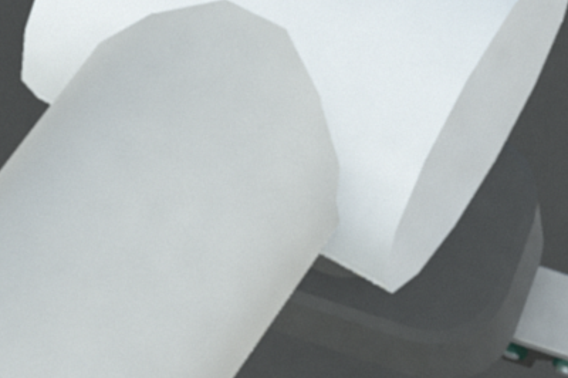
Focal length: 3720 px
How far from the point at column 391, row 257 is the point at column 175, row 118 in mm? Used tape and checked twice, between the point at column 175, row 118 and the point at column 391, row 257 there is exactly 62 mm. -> 62
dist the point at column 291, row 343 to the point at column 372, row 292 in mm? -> 188
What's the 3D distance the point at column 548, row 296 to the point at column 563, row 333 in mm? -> 11
